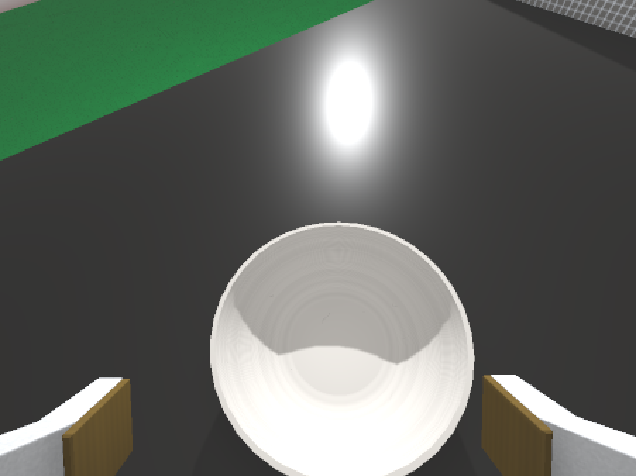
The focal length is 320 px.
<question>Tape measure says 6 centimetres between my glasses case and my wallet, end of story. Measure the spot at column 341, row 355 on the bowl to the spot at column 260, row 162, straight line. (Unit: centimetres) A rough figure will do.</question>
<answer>21 centimetres.</answer>
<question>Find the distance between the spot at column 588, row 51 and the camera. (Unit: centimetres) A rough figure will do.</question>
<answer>40 centimetres.</answer>
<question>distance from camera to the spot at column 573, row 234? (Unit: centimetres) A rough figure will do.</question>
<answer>27 centimetres.</answer>
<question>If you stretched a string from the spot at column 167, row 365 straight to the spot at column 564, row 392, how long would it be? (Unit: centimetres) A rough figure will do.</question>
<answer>26 centimetres.</answer>
